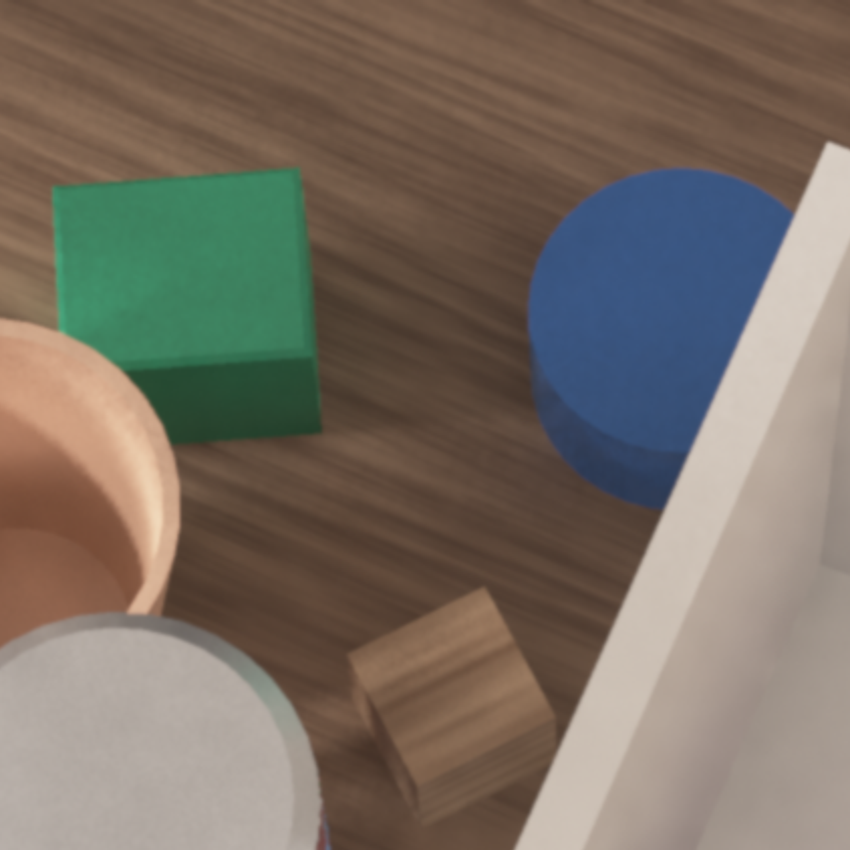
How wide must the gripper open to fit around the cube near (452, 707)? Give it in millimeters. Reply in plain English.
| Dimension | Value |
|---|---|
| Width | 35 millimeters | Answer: 35 millimeters
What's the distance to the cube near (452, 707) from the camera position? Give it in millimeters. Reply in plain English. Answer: It's 1172 millimeters away.
